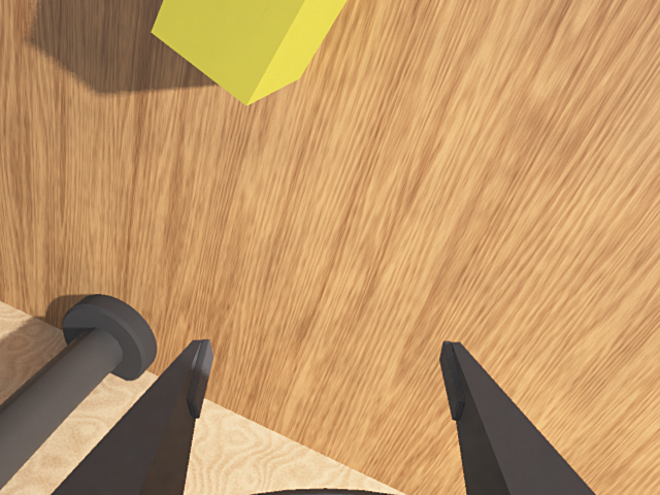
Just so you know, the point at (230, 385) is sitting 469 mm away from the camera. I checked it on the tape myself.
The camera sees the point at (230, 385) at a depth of 469 mm.
